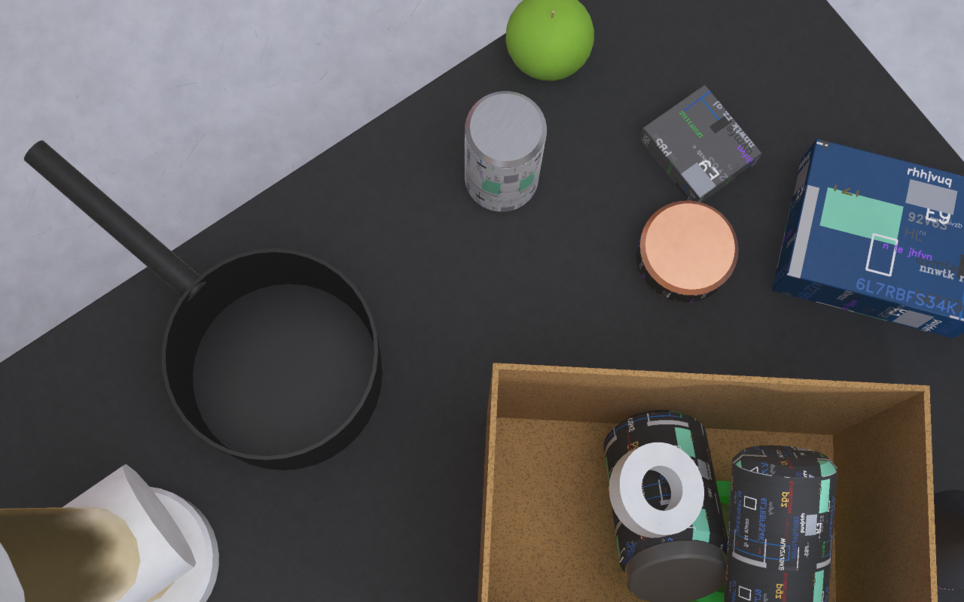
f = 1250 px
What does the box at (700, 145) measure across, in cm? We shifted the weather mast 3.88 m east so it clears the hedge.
Looks like 7.6 cm.
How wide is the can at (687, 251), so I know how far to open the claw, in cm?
Around 8.4 cm across.
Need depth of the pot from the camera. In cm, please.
107.9 cm.
